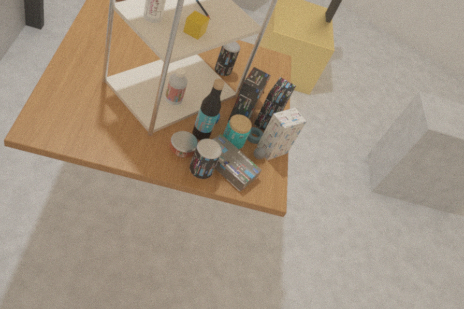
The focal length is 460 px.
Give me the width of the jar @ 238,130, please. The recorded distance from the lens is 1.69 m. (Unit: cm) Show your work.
Depth ~ 169.0 cm, as given
Opposite edges: (227, 125), (248, 135)
Size in pixels = sqrt((248 - 227)**2 + (135 - 125)**2) = 23 px
True size = depth * size in pixels / focal length = 169.0 * 23 / 460 = 8.4 cm
